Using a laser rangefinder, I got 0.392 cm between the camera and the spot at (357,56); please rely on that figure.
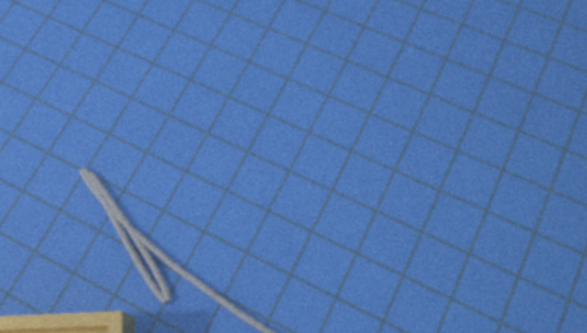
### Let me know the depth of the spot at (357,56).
That 0.392 cm doesn't fit this picture. I'd estimate 0.392 m.

